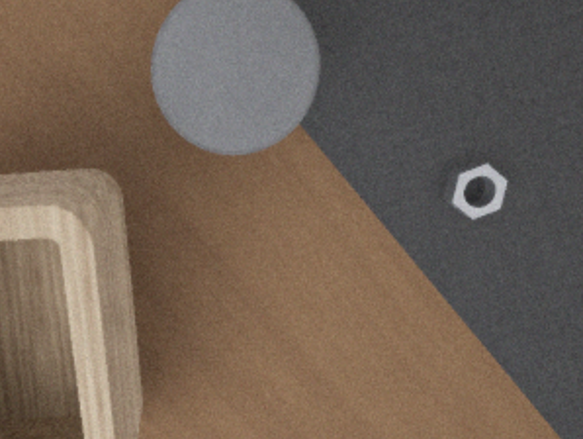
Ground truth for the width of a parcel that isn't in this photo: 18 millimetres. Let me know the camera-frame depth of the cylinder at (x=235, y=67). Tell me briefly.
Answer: Roughly 185 millimetres.
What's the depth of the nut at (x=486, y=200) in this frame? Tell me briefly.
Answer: Somewhere near 236 millimetres.
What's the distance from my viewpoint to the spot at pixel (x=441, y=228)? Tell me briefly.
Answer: Depth: 241 millimetres.
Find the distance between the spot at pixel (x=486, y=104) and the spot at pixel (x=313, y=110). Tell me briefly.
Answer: Somewhere around 57 millimetres.
